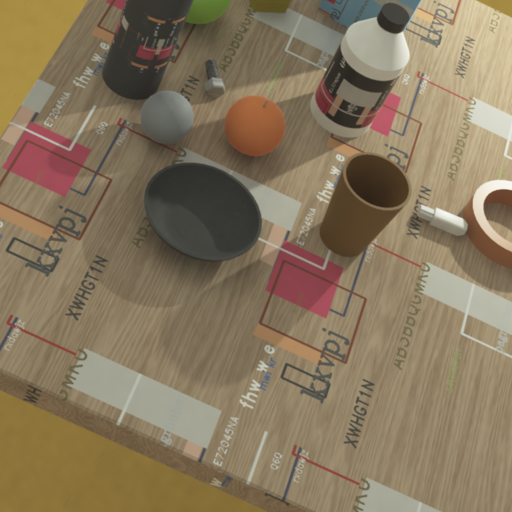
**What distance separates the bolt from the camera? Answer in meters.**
around 1.4 m

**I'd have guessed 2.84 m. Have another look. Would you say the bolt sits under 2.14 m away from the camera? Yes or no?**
yes

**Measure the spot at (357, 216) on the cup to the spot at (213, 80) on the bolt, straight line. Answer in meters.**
around 0.23 m

